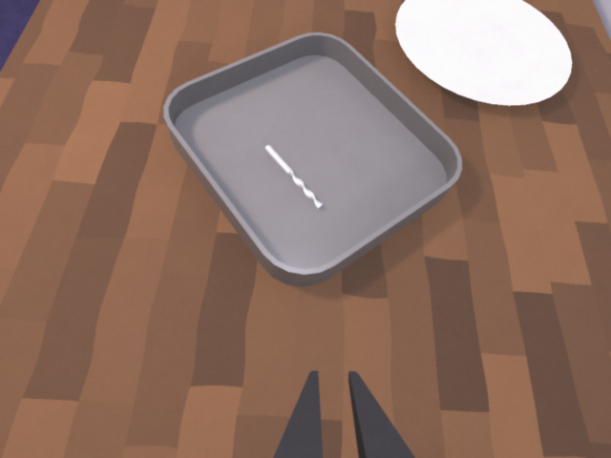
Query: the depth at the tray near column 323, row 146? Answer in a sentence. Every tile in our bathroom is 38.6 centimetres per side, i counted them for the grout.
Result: The tray near column 323, row 146 sits about 41.9 centimetres away.
